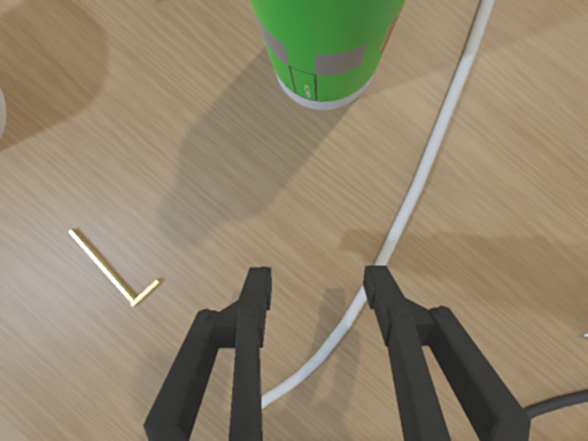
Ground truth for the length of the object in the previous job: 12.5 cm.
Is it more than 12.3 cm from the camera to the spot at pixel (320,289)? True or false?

true

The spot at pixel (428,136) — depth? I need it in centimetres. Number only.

17.7

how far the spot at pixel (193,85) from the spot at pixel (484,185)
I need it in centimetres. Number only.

17.5

